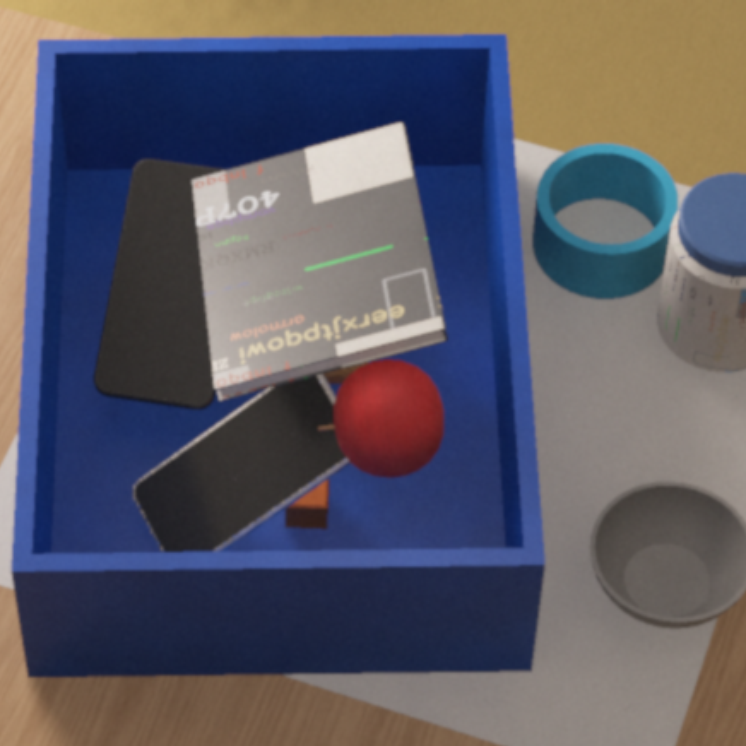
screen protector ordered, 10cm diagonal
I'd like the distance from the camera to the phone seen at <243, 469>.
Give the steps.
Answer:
True span ≈ 13.7 cm
Edges: (152, 535), (333, 409)
Apparent span = √((333 − 152)² + (535 − 409)²) = 221 px
Focal length ≈ 2910 px
Depth = focal length × true span / apparent span = 2910 × 13.7 / 221 = 180.4 cm
